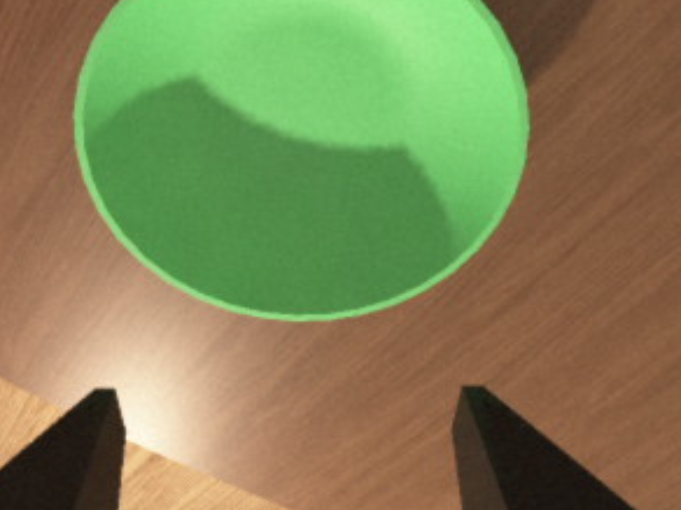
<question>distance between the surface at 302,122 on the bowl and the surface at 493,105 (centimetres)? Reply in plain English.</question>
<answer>Approximately 6.8 cm.</answer>
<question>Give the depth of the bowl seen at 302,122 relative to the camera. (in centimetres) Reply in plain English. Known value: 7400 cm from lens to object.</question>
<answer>Roughly 24.9 cm. The 7400 cm figure must have the wrong number or unit.</answer>
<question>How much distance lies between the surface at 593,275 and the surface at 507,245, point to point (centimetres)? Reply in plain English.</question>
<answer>Somewhere around 4.5 cm.</answer>
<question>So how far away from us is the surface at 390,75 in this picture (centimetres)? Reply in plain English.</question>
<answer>It's about 23.9 cm away.</answer>
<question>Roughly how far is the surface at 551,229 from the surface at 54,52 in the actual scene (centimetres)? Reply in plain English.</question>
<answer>Roughly 20.4 cm.</answer>
